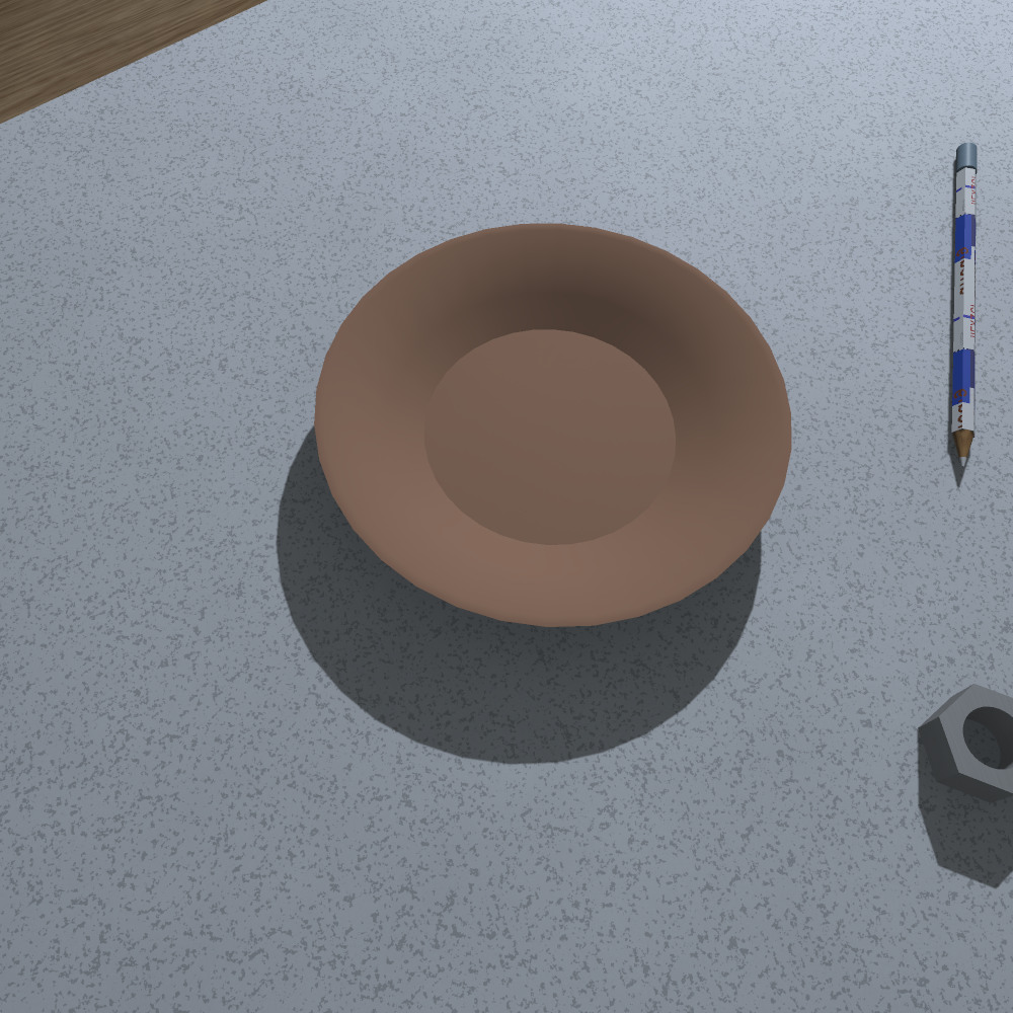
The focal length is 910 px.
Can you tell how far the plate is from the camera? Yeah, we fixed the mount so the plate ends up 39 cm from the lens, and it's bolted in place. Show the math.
Distance = 39.0 cm (given)
Answer: 39.0 cm
